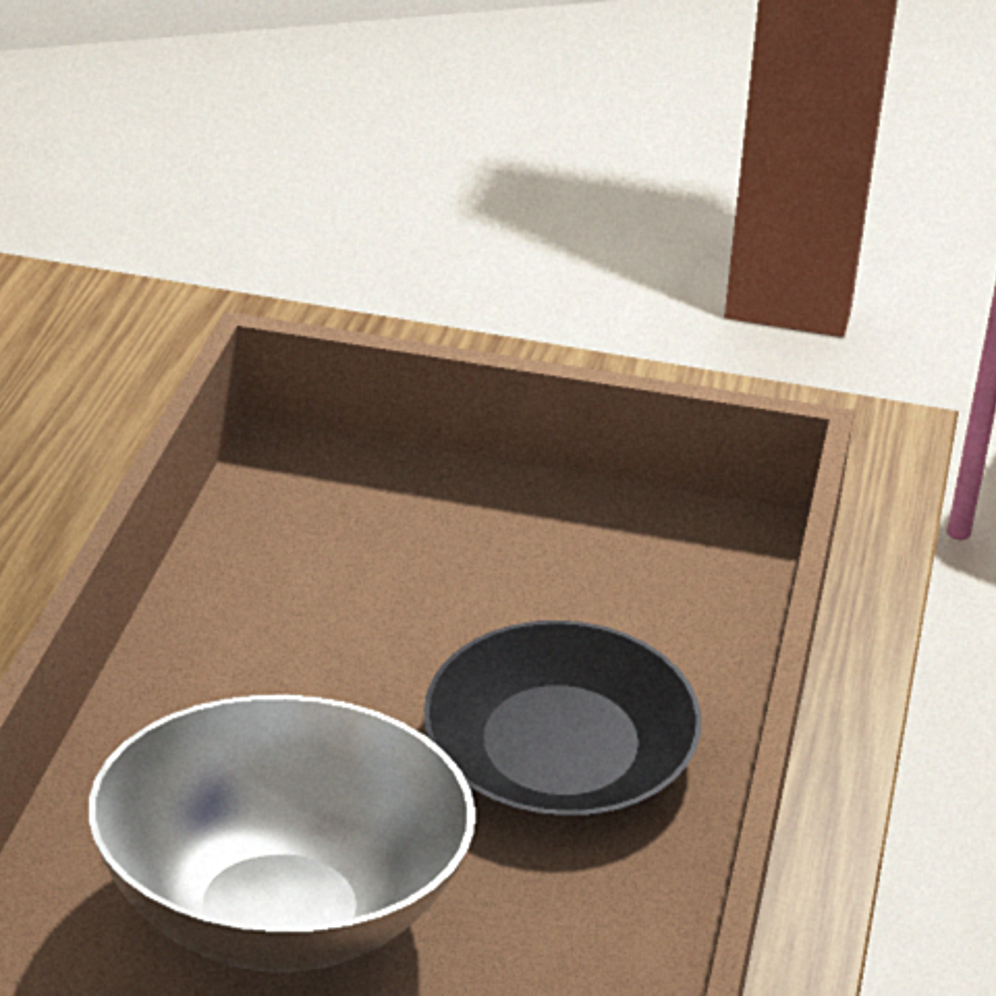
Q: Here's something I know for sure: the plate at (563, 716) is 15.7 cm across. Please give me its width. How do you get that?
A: Real size ≈ 15.7 cm (from the question)
Answer: 15.7 cm
